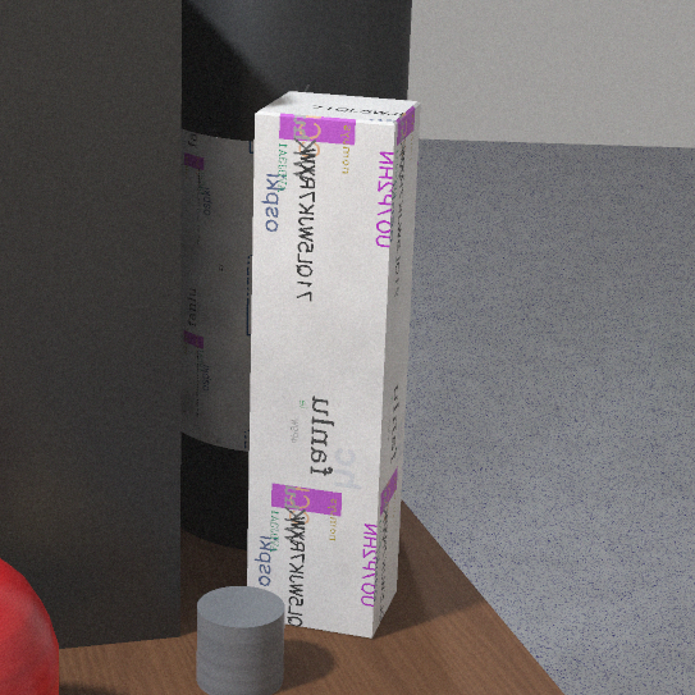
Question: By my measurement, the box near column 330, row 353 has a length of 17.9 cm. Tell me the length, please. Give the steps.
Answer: Real size = 17.9 cm (as stated)
So the length is 17.9 cm.
